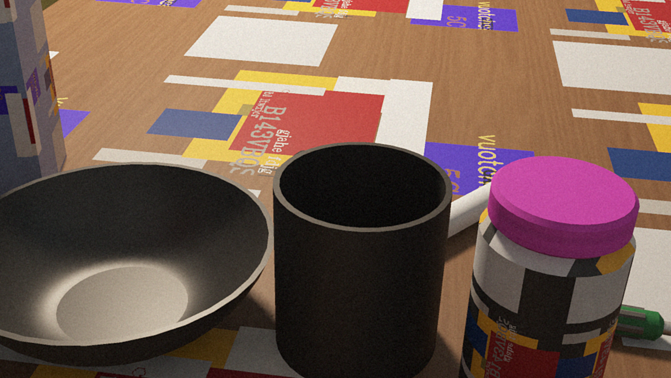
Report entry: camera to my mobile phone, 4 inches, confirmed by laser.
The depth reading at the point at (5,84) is 18 inches.
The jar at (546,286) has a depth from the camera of 12 inches.
